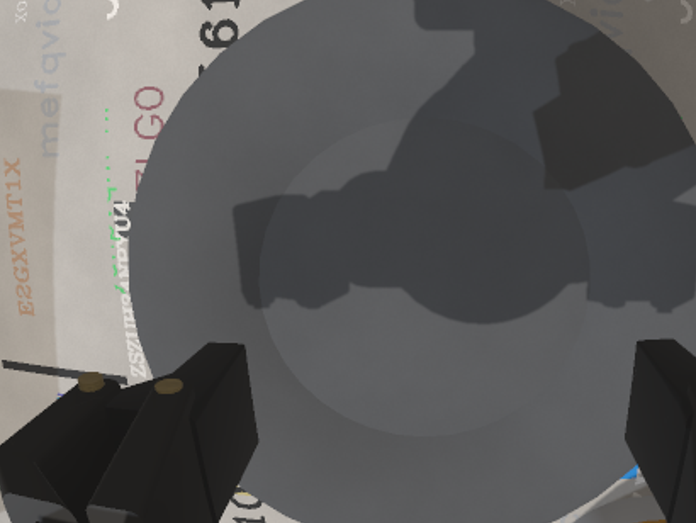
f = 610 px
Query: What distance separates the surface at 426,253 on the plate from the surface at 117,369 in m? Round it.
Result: around 0.11 meters
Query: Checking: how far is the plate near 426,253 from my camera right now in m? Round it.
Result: around 0.17 meters
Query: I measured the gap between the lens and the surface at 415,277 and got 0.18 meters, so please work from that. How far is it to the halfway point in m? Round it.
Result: 0.09 meters
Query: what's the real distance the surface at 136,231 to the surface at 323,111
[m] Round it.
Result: around 0.07 meters
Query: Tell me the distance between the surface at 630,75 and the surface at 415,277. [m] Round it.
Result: around 0.08 meters
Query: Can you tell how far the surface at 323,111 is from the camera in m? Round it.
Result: around 0.17 meters
